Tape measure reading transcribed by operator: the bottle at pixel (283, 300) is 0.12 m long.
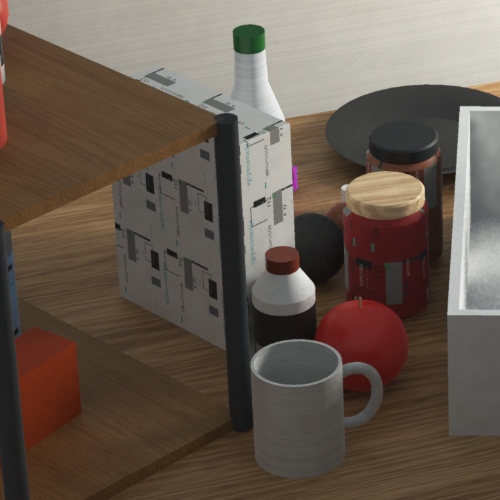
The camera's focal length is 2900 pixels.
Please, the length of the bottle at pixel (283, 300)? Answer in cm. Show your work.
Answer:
Physical size = 12.0 cm (as stated)
Answer: 12.0 cm
